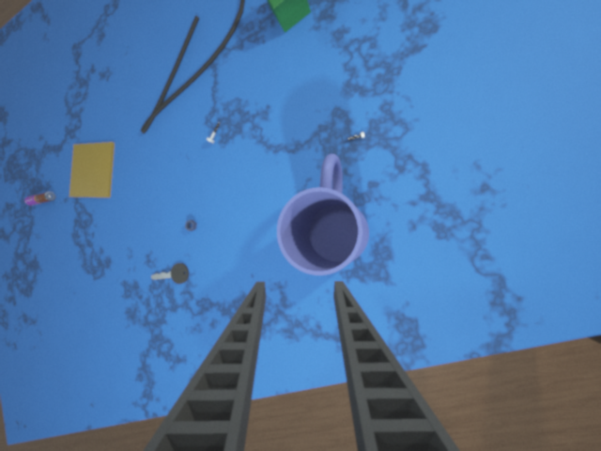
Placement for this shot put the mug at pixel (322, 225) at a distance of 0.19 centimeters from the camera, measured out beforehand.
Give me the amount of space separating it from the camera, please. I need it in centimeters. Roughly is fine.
It looks closer to 29 centimeters, so I'd double-check that 0.19 centimeters.

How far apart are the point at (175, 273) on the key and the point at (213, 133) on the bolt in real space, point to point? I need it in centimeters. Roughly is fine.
19 centimeters

